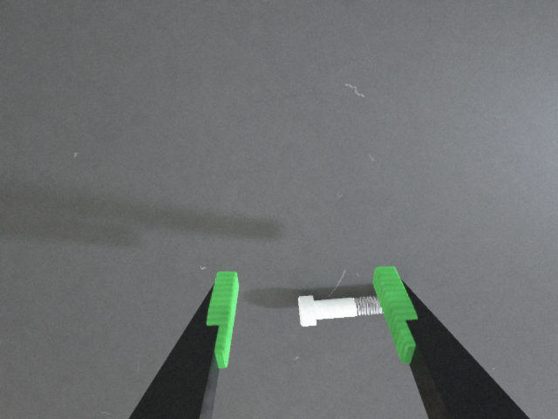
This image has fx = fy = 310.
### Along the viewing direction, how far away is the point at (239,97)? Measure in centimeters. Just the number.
9.3

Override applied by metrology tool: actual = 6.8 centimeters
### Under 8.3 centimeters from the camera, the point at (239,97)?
Yes

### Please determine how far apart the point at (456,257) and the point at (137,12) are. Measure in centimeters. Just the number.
10.3

